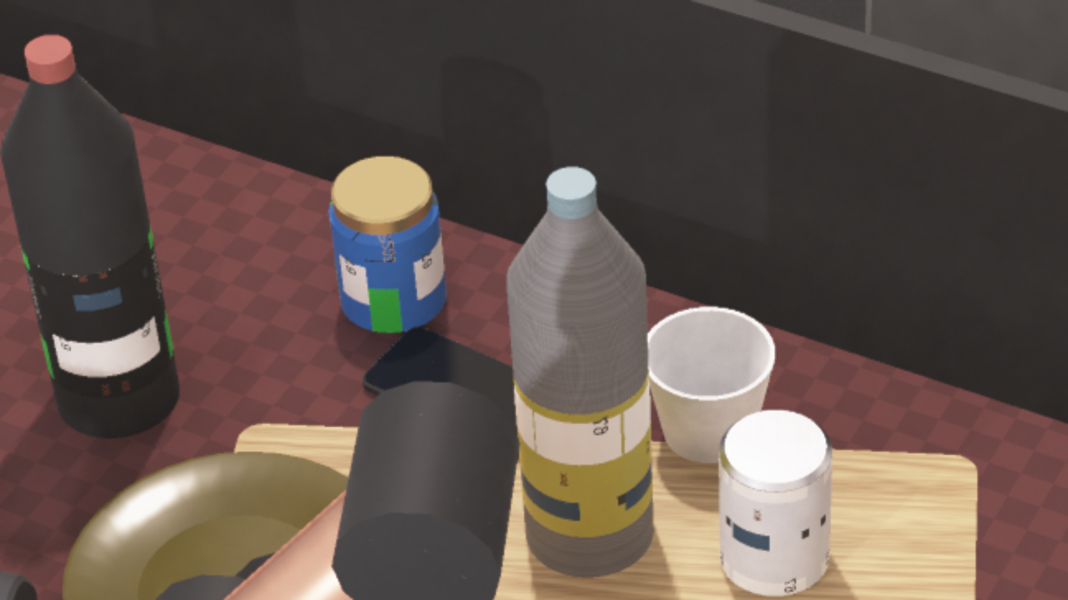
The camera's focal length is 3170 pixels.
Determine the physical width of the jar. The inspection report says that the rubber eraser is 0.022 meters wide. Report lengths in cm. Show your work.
Distance from the camera ≈ 225.7 cm
Edges: (335, 250), (441, 238)
Size in the image = sqrt((441 - 335)^2 + (250 - 238)^2) = 107 px
Physical size = distance from the camera * size in the image / focal length = 225.7 * 107 / 3170 = 7.6 cm
